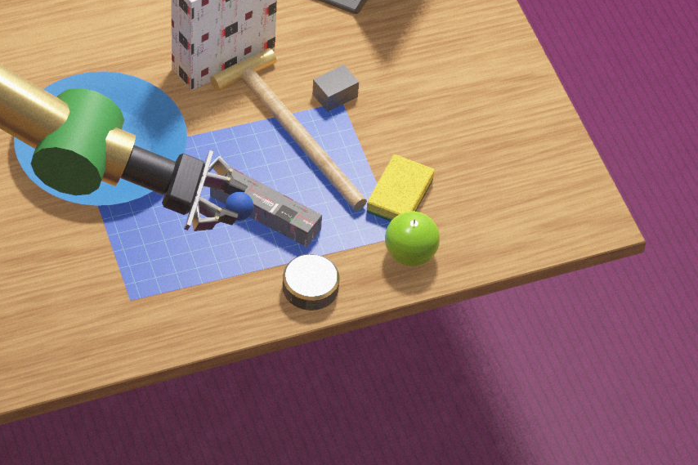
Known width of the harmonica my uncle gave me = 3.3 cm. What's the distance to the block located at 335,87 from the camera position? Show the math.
Physical size ~ 6.9 cm
Edge pixels: (316, 97), (354, 78)
Size in the image = sqrt((354 - 316)**2 + (97 - 78)**2) = 42 px
Focal length ~ 2550 px
Distance from the camera = focal length * physical size / size in the image = 2550 * 6.9 / 42 = 418.9 cm
